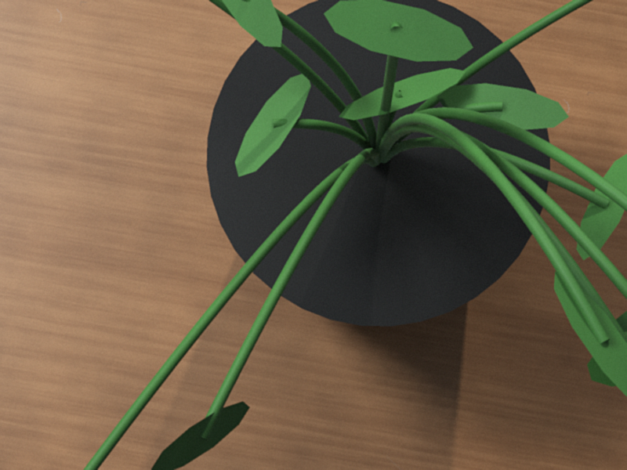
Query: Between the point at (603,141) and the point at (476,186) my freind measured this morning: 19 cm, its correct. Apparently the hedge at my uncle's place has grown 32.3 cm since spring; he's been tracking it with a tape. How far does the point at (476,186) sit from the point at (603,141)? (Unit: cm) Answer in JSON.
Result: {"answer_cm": 19}
